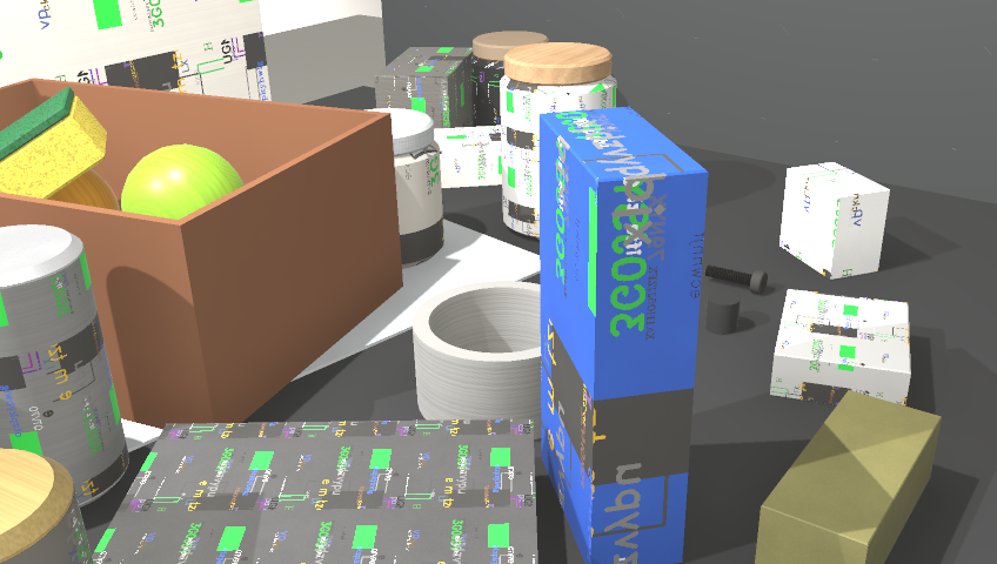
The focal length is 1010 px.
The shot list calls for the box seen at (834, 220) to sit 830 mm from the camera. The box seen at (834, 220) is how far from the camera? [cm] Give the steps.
True size ≈ 7.1 cm
Endpoints: (782, 215), (883, 226)
Size in pixels = √((883 - 782)² + (226 - 215)²) = 102 px
Depth = focal length × true size / size in pixels = 1010 × 7.1 / 102 = 70.3 cm
